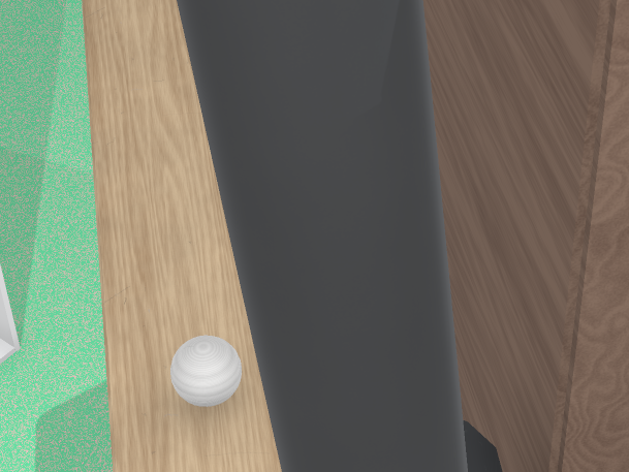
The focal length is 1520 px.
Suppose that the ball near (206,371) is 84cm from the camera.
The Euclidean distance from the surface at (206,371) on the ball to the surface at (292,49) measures 48.6cm.
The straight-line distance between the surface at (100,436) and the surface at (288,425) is 157.9cm.
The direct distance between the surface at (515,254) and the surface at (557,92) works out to 10.2cm.
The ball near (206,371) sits 84cm from the camera.
